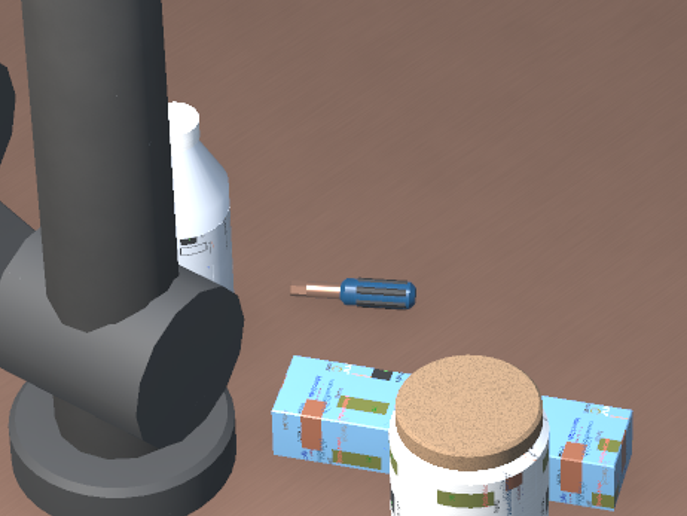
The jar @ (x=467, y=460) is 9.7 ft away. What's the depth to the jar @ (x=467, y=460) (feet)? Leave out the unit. 9.7
